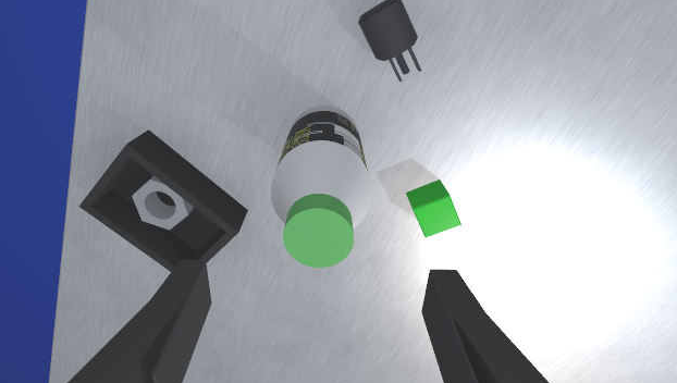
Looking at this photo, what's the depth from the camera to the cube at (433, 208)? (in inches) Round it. 10 in
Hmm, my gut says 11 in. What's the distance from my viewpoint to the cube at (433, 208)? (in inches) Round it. 10 in
